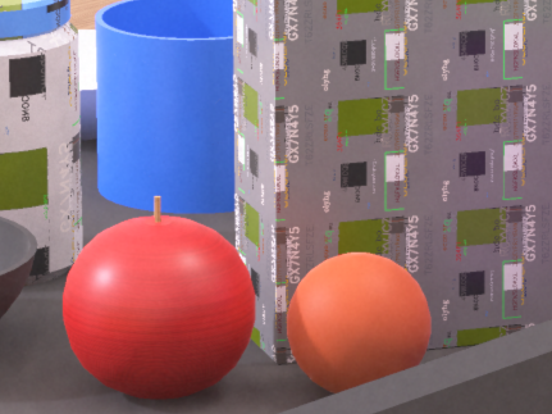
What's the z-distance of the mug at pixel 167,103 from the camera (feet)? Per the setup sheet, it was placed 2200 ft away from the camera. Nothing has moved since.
I think there's been a mix-up: it looks like 7.6 ft, not 2200 ft.
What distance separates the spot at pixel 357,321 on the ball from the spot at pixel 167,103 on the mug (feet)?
Roughly 1 ft
